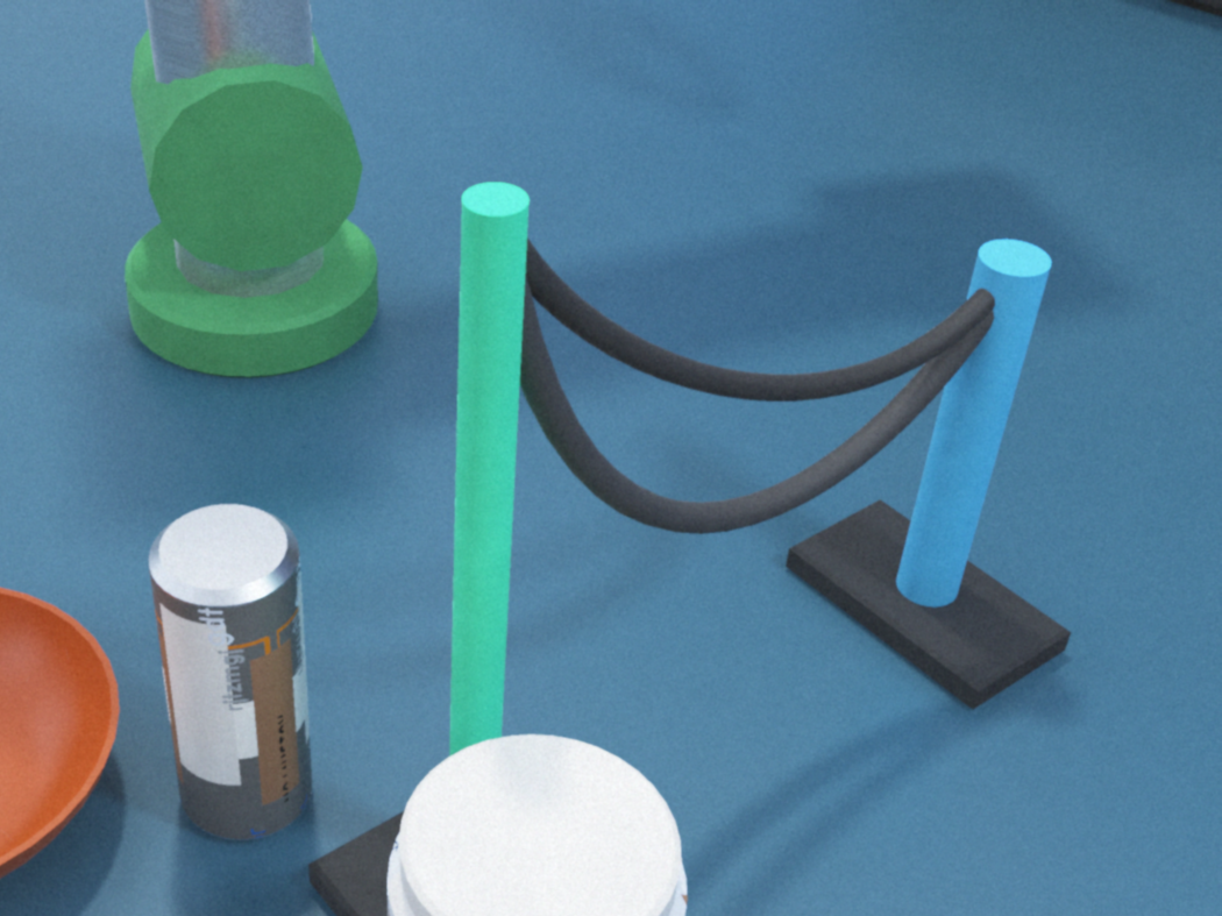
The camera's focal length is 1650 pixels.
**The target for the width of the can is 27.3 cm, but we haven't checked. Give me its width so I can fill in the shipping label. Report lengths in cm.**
That'd be about 5.1 cm.

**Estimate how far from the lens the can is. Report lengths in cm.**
I'd estimate 58.4 cm.

